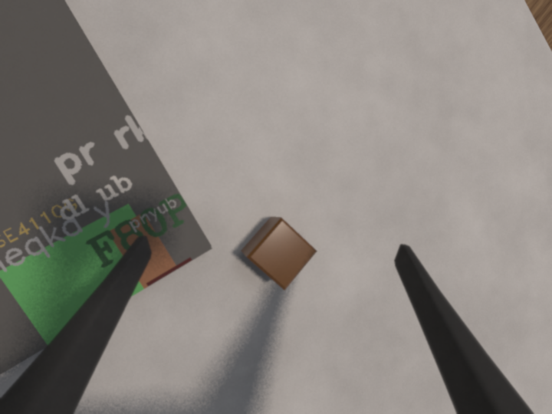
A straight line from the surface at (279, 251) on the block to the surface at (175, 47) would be 113 millimeters long.
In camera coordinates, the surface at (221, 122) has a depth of 149 millimeters.
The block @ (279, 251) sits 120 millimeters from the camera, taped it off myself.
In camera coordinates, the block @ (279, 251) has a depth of 120 millimeters.
